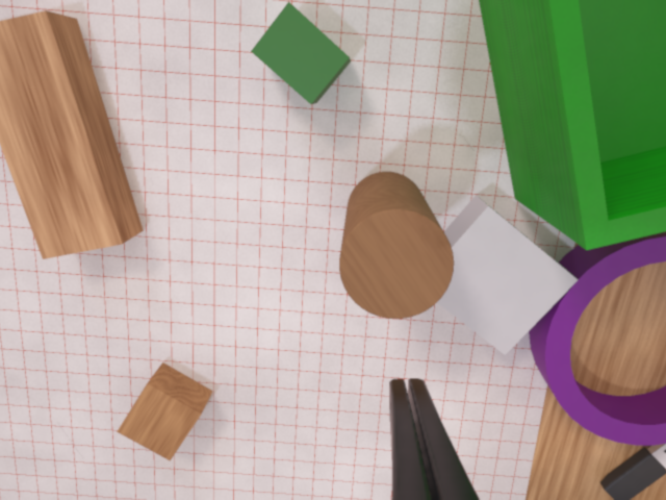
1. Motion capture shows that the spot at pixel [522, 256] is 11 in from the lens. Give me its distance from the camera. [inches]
The camera is 11 in from the spot at pixel [522, 256].
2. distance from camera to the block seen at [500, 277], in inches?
11.2 in from the camera.
